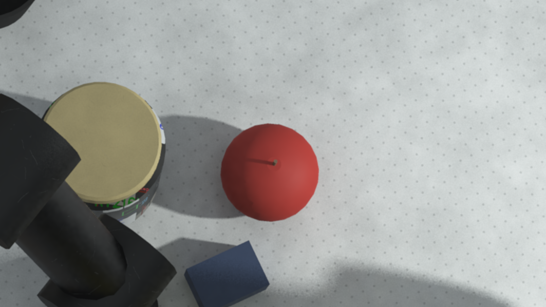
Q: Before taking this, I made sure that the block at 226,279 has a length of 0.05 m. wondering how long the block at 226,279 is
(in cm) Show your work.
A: Actual size: about 5.0 cm (given)
No estimate is needed, so the answer is 5.0 cm.
